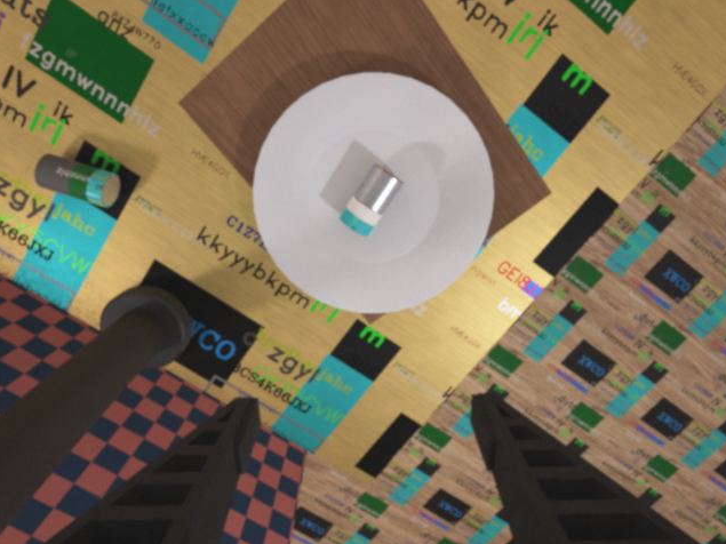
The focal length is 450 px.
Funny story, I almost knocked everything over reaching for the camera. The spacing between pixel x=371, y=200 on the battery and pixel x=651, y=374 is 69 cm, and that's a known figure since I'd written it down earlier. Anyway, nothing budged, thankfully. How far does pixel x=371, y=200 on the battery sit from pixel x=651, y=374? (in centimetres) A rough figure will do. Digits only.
69
